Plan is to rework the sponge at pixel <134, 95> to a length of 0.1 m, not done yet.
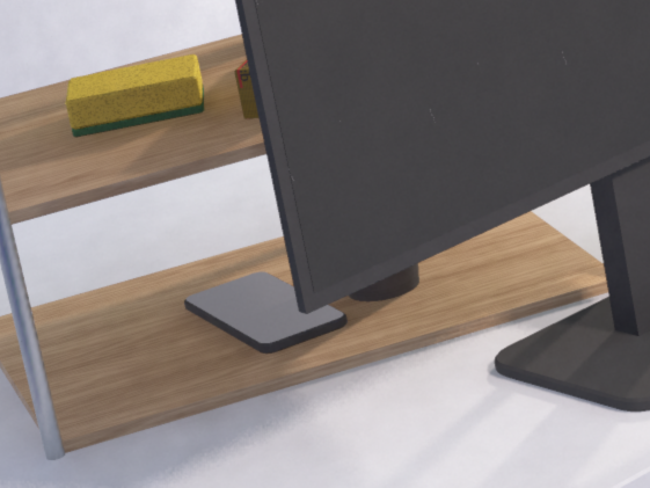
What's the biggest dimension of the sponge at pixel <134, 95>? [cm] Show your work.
Depth ≈ 225.1 cm
Opposite edges: (68, 108), (201, 82)
Span in the image = √((201 - 68)² + (108 - 82)²) = 136 px
Focal length ≈ 3060 px
Physical span = depth · span in the image / focal length = 225.1 · 136 / 3060 = 10.0 cm
